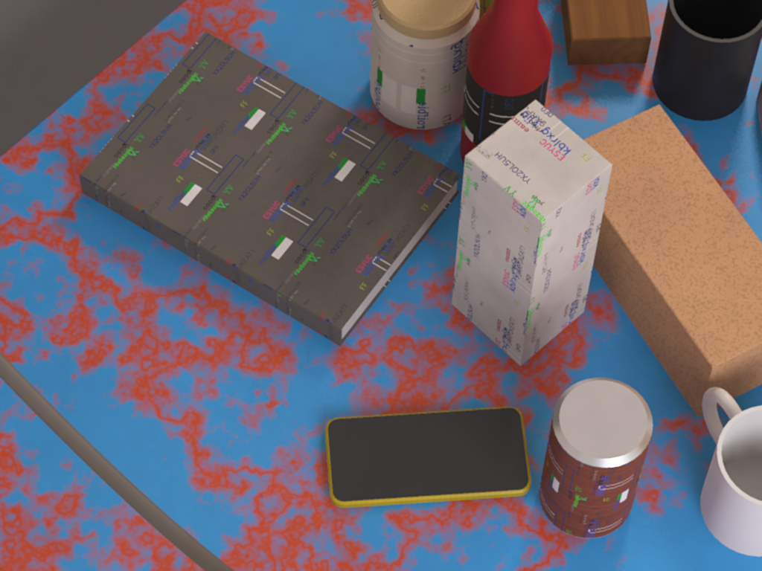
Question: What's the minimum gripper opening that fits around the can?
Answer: around 0.06 metres

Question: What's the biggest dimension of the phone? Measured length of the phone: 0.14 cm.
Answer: Roughly 0.14 metres. The 0.14 cm figure must have the wrong number or unit.

